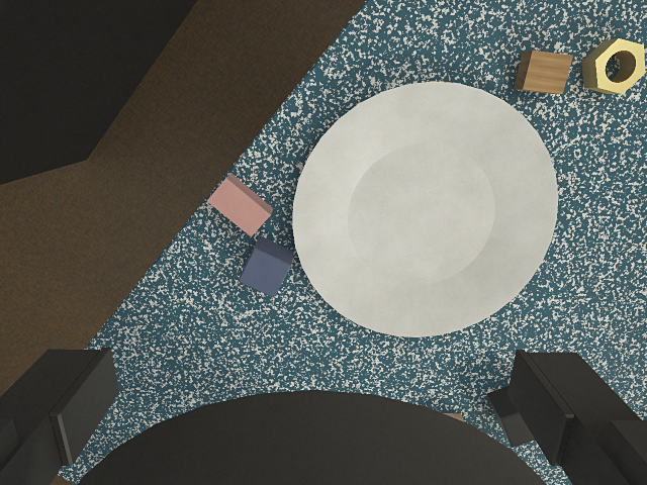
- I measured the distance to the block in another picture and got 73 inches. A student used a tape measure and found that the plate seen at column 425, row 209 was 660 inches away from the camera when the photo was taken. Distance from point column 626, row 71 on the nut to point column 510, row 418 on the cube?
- about 13.4 inches
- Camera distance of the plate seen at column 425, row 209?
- That 660 inches doesn't fit this picture. I'd estimate 16.2 inches.
